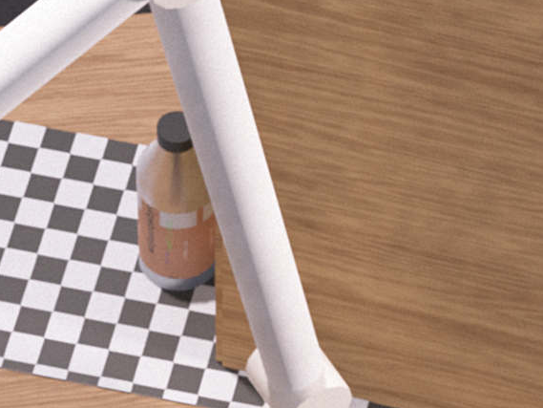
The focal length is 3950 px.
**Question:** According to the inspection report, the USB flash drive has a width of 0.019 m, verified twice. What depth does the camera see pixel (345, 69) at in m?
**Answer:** 2.68

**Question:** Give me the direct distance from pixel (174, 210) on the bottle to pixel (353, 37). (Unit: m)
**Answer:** 0.35

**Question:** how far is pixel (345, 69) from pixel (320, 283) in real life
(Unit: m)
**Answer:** 0.25

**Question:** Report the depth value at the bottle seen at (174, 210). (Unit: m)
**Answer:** 2.96

